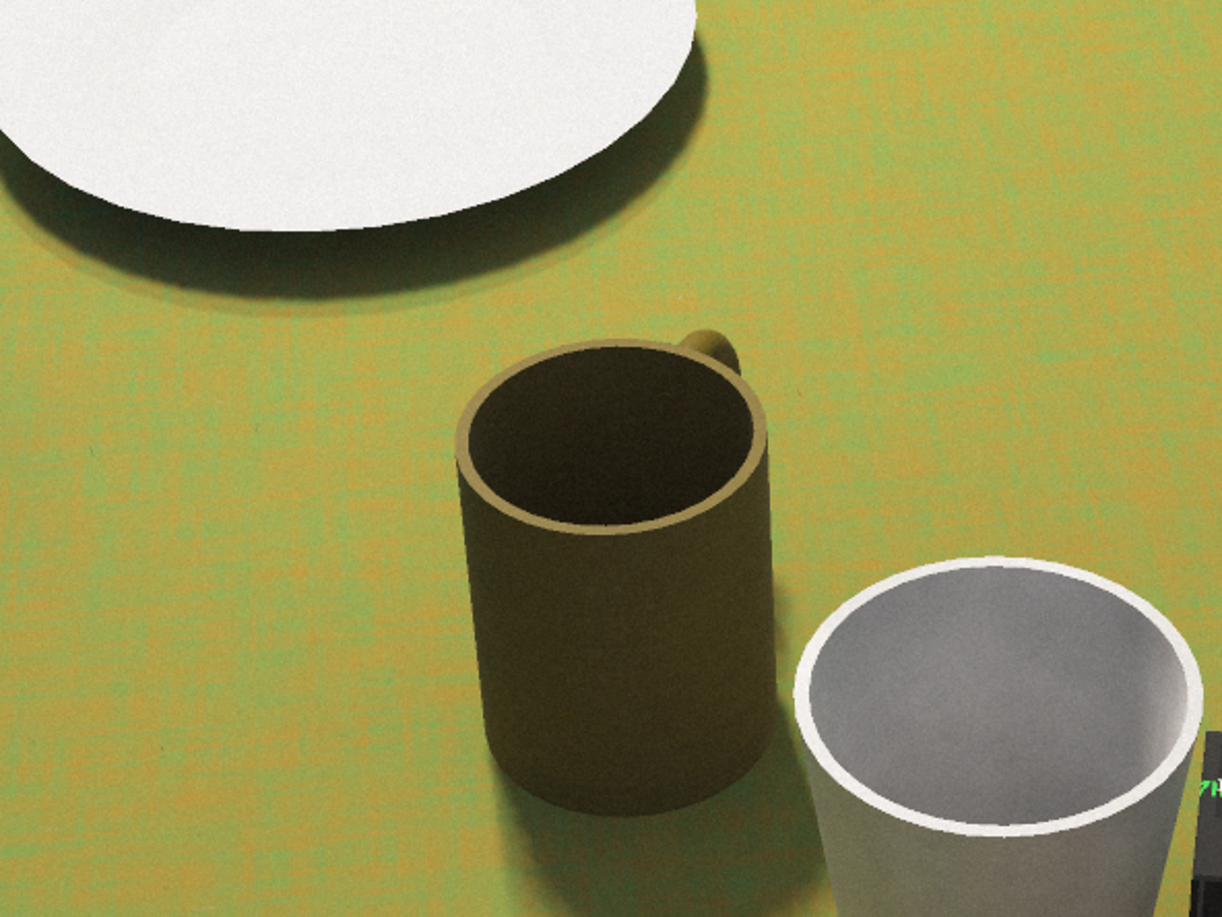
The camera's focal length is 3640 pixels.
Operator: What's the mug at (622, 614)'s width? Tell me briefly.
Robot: For the mug at (622, 614), the width is 6.8 cm.
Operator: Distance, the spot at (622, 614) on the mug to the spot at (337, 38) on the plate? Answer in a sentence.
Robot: A straight line from the spot at (622, 614) on the mug to the spot at (337, 38) on the plate would be 34.7 cm long.
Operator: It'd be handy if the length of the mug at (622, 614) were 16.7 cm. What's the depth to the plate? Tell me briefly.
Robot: The plate is at a depth of 109 cm.
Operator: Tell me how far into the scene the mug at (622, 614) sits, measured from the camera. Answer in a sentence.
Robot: The distance between the lens and the mug at (622, 614) is 80.3 cm.
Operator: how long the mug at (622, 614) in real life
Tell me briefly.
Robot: Along its longest axis, the mug at (622, 614) measures 11 cm.
